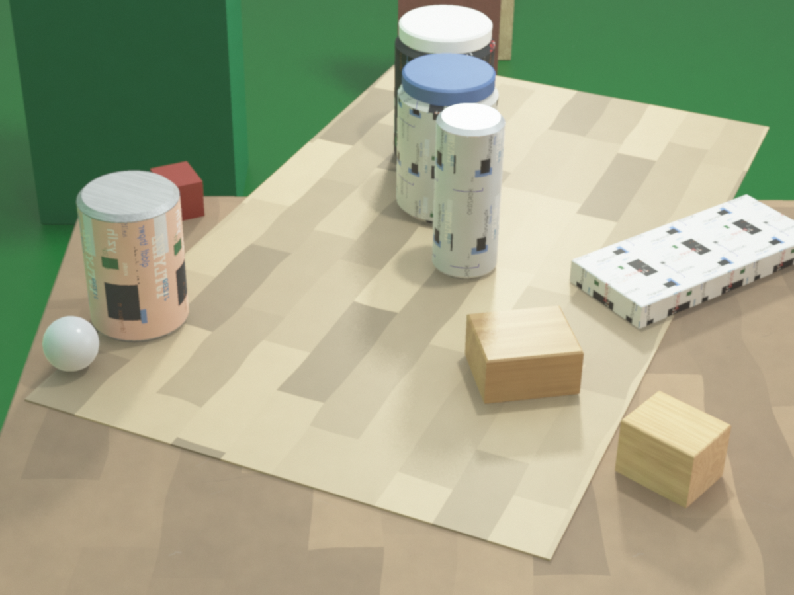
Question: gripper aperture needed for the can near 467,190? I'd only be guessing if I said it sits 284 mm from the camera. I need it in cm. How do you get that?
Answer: Distance from the camera ≈ 111.3 cm
Opposite edges: (434, 190), (501, 192)
Apparent span = √((501 − 434)² + (192 − 190)²) = 67 px
Focal length ≈ 1430 px
Physical span = distance from the camera × apparent span / focal length = 111.3 × 67 / 1430 = 5.2 cm
